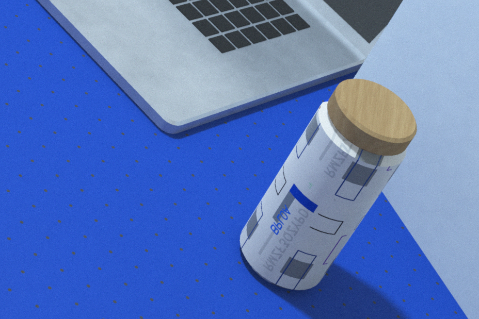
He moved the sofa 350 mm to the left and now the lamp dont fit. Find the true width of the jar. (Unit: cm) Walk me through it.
Depth ≈ 96.5 cm
Opposite edges: (287, 157), (367, 212)
Span in the image = √((367 - 287)² + (212 - 157)²) = 97 px
Focal length ≈ 1540 px
True span = depth × span in the image / focal length = 96.5 × 97 / 1540 = 6.1 cm
